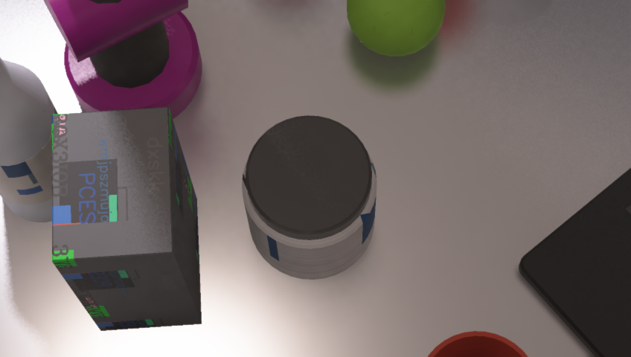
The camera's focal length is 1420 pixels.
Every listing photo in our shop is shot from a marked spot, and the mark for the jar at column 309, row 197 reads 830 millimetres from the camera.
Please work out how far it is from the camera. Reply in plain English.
The jar at column 309, row 197 has a depth from the camera of 830 millimetres.
